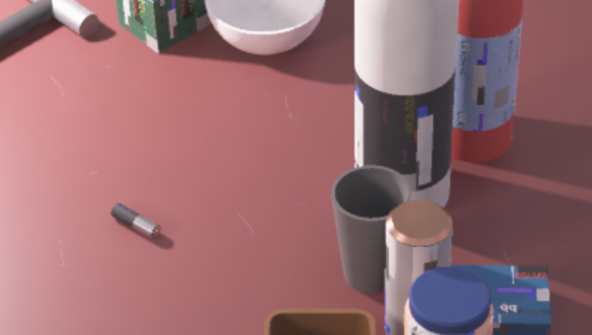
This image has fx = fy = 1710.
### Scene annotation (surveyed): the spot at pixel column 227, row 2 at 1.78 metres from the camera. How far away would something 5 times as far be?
8.9 metres.

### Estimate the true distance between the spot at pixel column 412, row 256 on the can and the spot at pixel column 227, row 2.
0.5 metres.

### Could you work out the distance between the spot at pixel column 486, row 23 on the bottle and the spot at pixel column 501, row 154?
0.17 metres.

